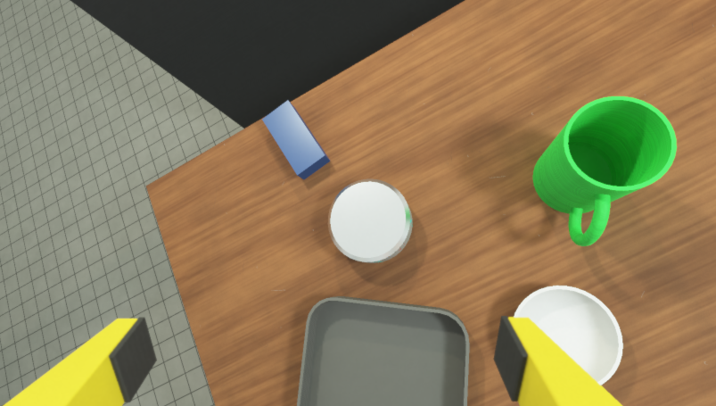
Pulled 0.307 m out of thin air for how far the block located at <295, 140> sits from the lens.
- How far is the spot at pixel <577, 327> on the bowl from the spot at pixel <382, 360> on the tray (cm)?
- I get 18.4 cm.
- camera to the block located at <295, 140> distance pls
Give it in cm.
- I'd say 42.5 cm.
